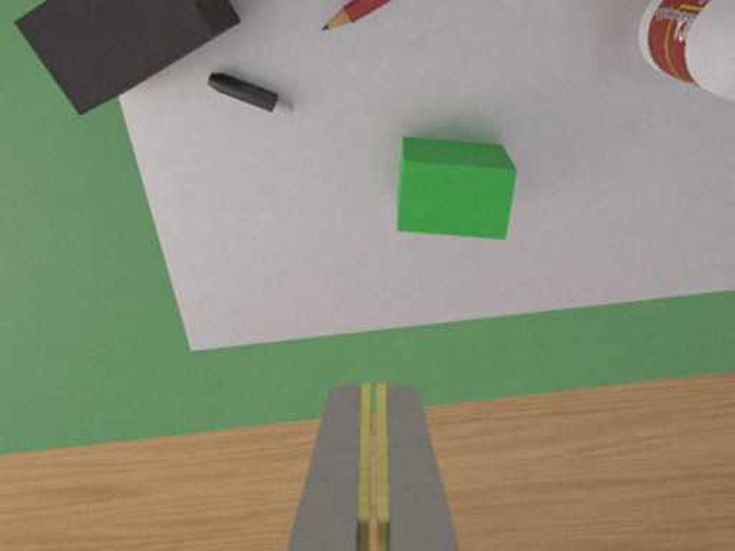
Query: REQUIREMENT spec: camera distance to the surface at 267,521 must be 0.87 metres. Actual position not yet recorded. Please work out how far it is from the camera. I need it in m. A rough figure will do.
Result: 1.5
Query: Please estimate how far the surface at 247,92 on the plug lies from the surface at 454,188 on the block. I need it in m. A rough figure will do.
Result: 0.13
